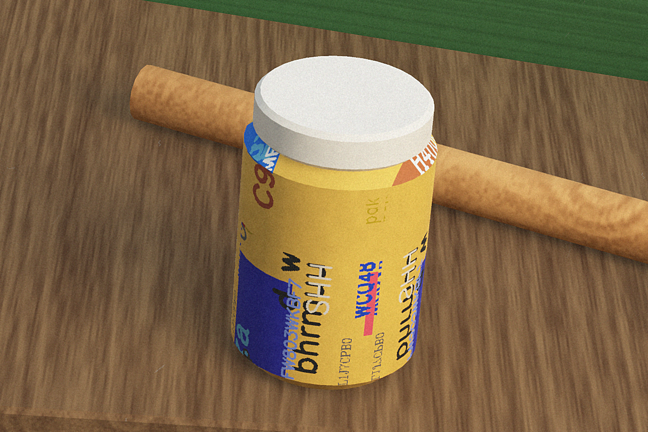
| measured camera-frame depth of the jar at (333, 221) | 0.925 m |
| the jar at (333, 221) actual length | 0.124 m |
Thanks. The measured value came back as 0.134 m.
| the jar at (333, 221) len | 0.134 m |
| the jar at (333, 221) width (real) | 0.076 m |
